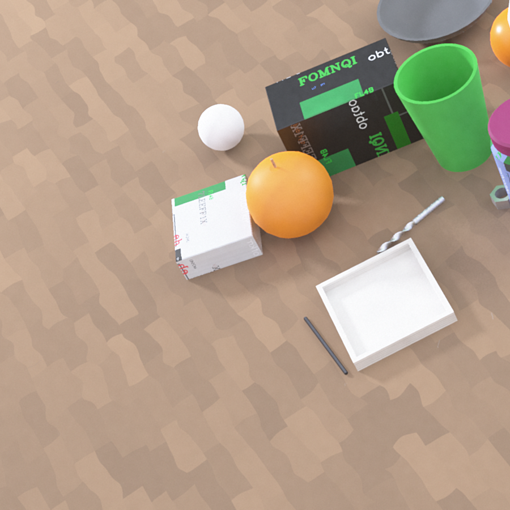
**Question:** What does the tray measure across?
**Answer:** 9 centimetres.

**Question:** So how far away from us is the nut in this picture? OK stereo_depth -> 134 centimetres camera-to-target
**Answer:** 134 centimetres.

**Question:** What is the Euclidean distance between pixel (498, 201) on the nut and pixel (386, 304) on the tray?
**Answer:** 13 centimetres.

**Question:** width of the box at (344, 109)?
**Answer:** 11 centimetres.

